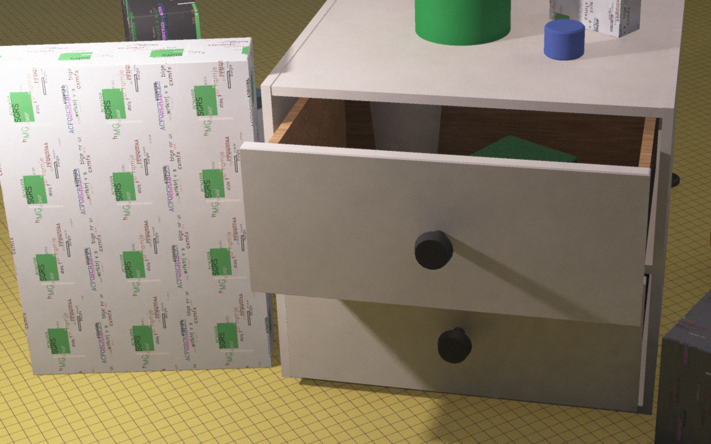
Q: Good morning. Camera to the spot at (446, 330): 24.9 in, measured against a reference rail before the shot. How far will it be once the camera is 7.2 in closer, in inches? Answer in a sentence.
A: That would be 17.7 in.
